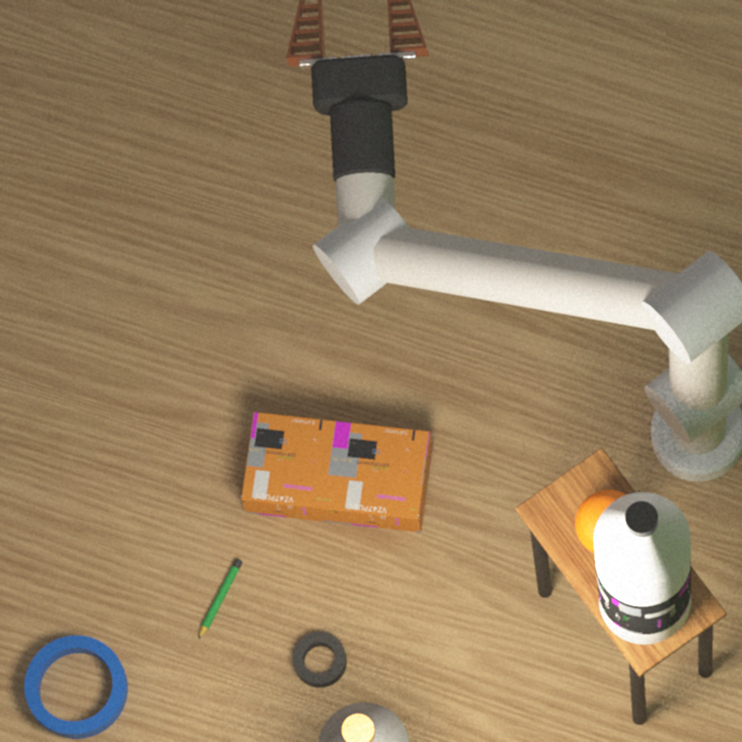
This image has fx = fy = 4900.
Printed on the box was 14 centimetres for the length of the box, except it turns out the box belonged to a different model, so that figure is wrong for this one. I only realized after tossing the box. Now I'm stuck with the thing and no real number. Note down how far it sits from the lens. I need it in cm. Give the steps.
Physical size ≈ 18.5 cm
Opposite edges: (247, 462), (427, 482)
Size in pixels = √((427 - 247)² + (482 - 462)²) = 181 px
Distance = focal length · physical size / size in pixels = 4900 · 18.5 / 181 = 500.8 cm
